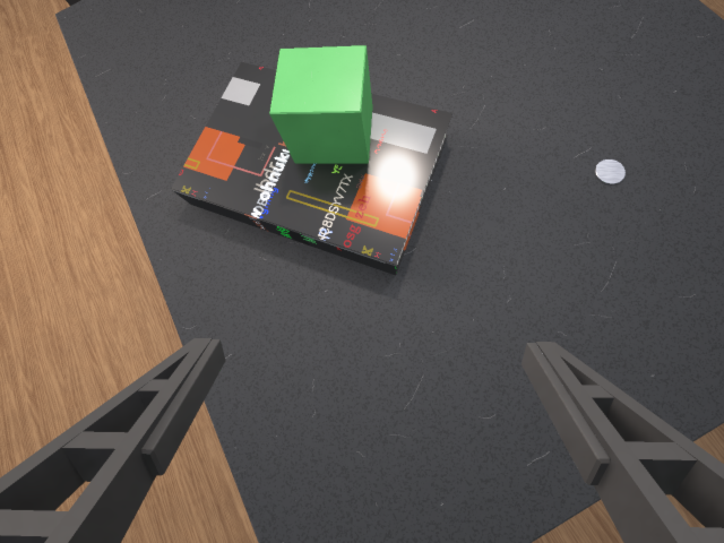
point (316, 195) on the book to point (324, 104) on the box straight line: 73 mm.
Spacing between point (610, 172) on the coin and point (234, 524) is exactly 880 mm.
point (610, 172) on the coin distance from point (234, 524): 880 mm.
